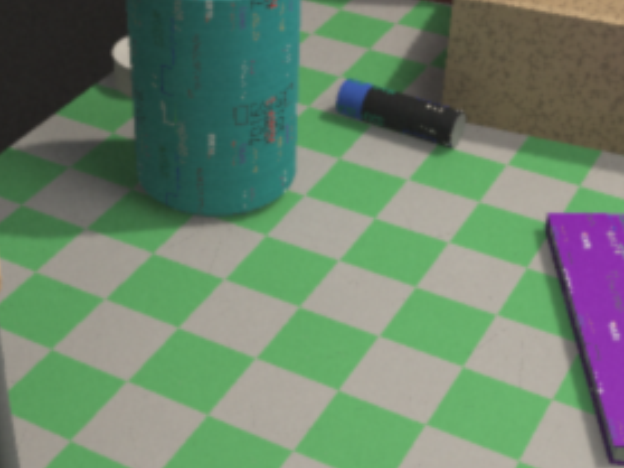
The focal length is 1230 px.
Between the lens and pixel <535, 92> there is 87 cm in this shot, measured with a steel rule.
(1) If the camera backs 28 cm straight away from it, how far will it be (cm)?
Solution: 115 cm
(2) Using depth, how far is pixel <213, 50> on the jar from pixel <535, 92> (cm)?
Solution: 26.2 cm
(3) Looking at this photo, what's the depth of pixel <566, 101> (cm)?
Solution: 86.6 cm
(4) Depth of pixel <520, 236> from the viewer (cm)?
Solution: 79.3 cm
